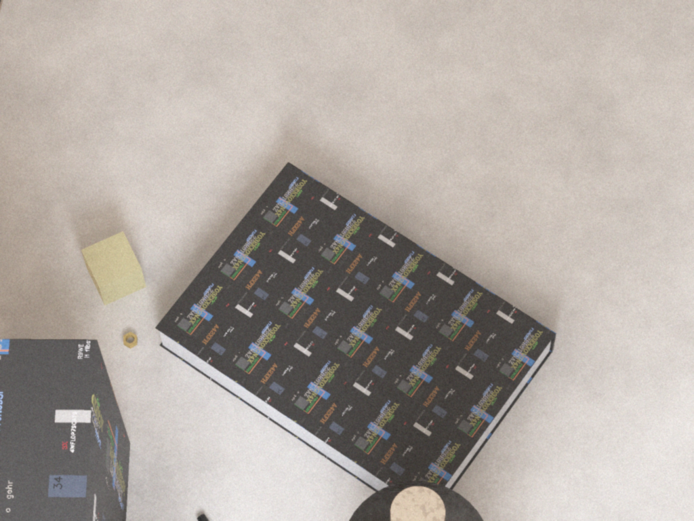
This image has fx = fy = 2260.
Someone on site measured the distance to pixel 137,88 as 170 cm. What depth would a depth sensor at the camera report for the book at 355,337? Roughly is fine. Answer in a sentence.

The z-distance from the camera to the book at 355,337 is 158 cm.

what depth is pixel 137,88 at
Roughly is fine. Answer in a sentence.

The camera is separated from pixel 137,88 by 170 cm.

